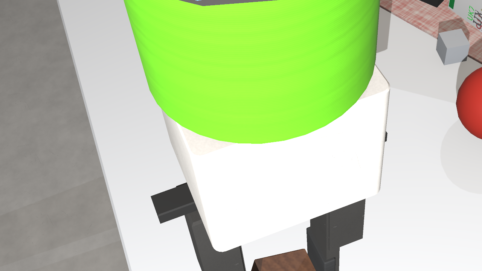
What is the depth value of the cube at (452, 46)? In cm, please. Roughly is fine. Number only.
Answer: 60
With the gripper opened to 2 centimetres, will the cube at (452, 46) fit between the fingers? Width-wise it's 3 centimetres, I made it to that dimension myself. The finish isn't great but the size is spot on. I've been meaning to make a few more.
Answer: No
